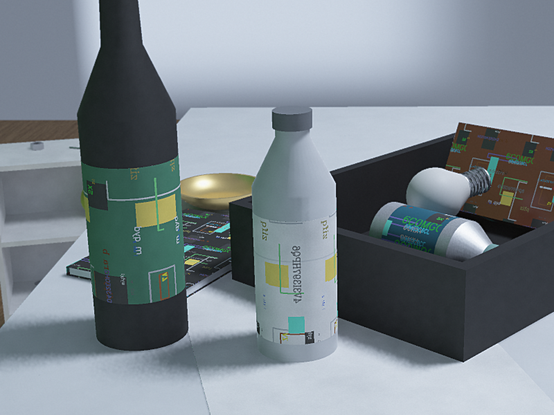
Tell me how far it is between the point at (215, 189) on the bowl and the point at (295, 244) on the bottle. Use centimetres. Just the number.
46.7

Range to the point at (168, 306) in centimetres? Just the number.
82.5

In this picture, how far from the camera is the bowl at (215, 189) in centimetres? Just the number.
122.5

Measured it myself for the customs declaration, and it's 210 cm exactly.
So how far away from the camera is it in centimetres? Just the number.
210

